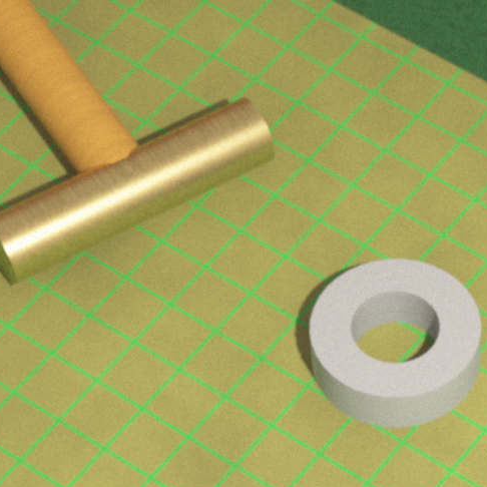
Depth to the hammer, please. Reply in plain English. 956 mm, roughly.
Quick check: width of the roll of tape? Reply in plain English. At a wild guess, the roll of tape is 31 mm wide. 60 mm
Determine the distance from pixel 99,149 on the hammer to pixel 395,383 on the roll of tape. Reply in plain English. Roughly 151 mm in a straight line.
